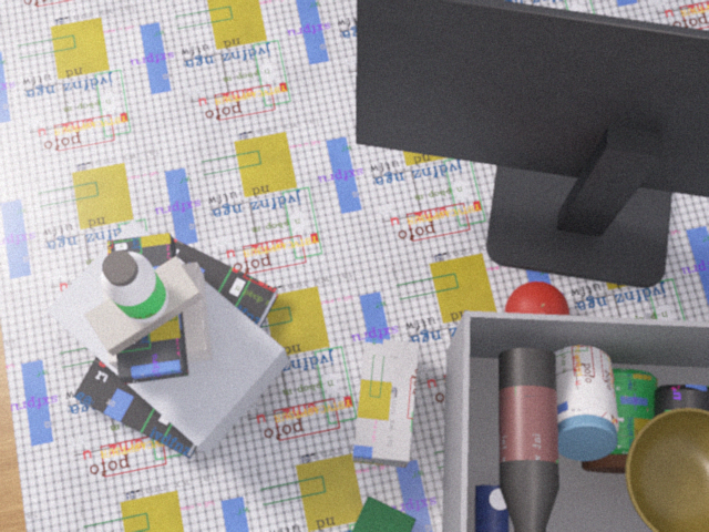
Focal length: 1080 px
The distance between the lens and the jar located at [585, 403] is 110.6 cm.
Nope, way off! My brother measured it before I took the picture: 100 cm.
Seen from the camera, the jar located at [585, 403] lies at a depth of 100 cm.
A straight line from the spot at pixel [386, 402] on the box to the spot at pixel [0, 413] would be 106.1 cm long.
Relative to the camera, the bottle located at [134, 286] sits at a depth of 87.4 cm.
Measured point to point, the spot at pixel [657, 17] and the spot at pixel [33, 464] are 87.2 cm apart.
